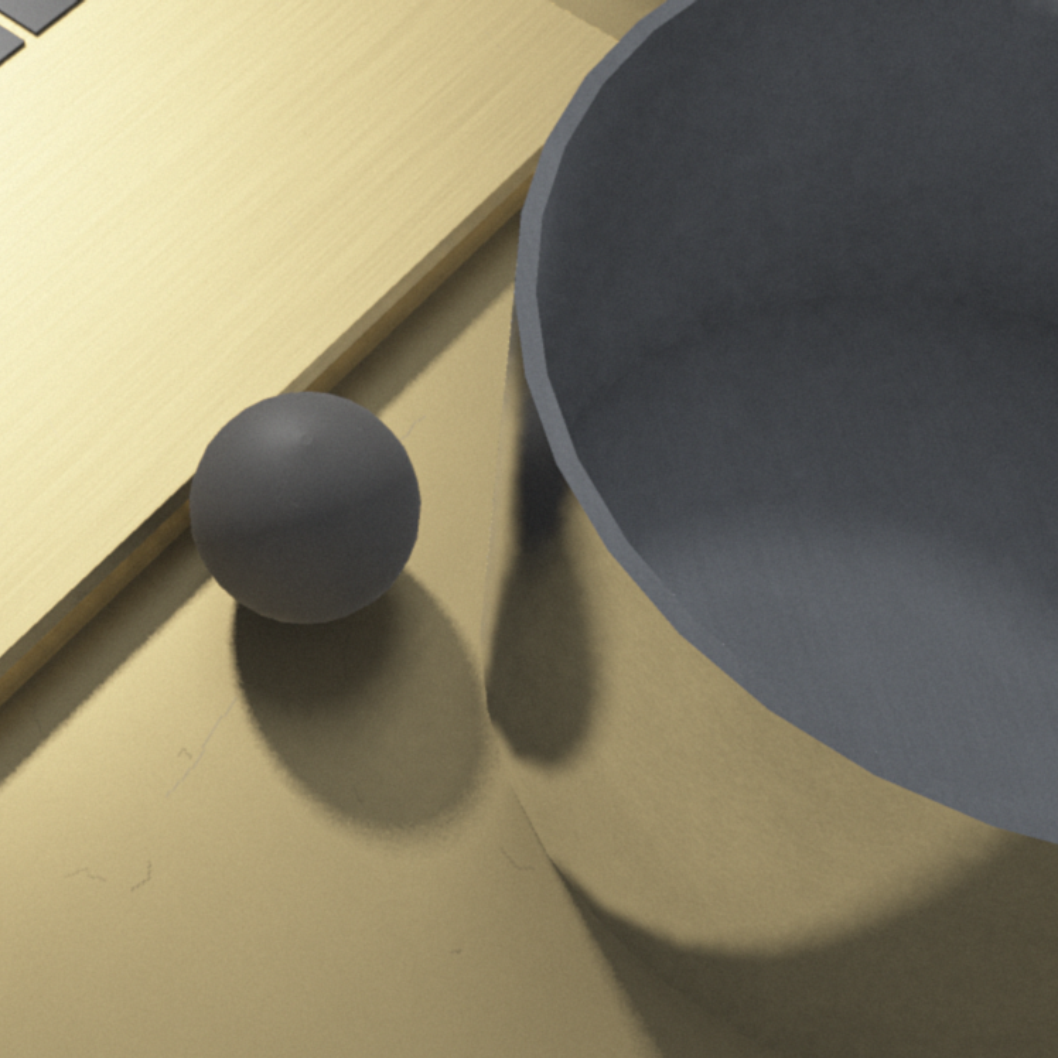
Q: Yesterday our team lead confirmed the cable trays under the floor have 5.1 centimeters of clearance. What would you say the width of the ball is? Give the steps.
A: Distance from the camera ≈ 35.9 cm
Edges: (190, 507), (420, 507)
Apparent size = 420 - 190 = 230 px
Focal length ≈ 2140 px
Real size = distance from the camera · apparent size / focal length = 35.9 · 230 / 2140 = 3.9 cm
